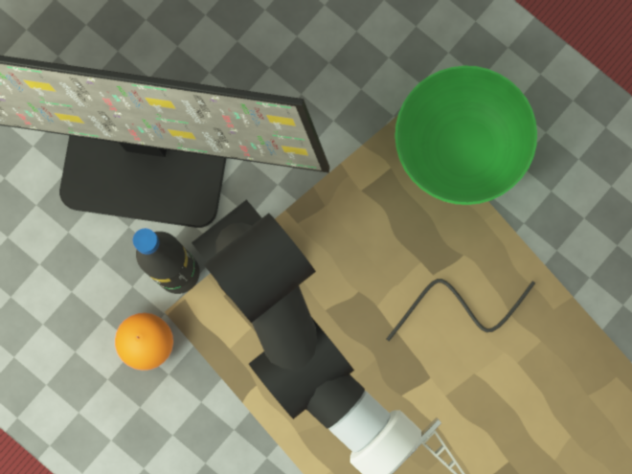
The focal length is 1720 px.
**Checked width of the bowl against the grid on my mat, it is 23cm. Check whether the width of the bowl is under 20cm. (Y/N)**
N

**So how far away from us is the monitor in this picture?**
Roughly 267cm

